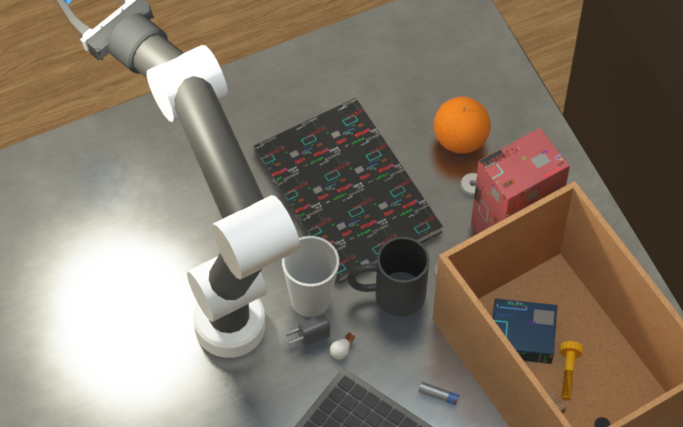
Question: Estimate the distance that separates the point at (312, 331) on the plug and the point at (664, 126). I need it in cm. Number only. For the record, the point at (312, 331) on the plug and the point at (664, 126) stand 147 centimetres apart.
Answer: 147

